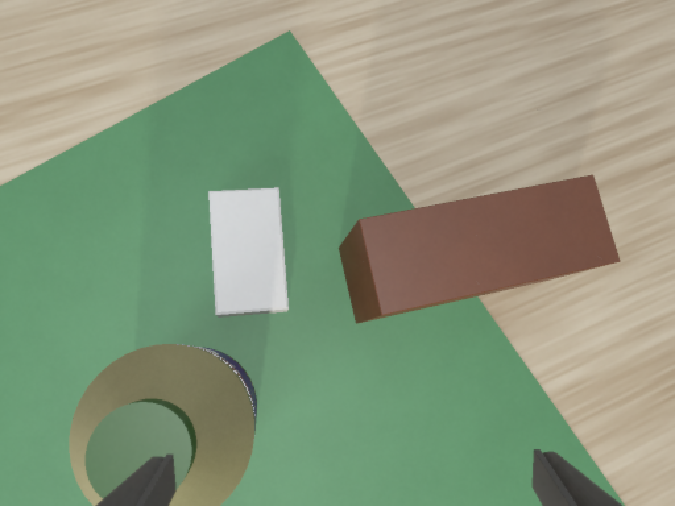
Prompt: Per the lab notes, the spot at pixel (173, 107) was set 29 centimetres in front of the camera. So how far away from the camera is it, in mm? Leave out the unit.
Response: 290

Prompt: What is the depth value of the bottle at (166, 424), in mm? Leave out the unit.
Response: 146

